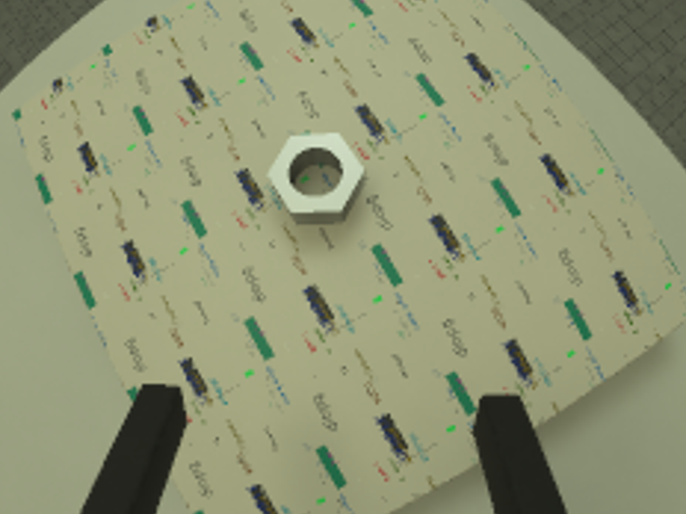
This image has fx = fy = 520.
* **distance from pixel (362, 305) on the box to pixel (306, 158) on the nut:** 6.3cm
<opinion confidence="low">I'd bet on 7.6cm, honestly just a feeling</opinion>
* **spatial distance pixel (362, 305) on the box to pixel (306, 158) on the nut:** 6.3cm
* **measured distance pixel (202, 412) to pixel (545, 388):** 13.8cm
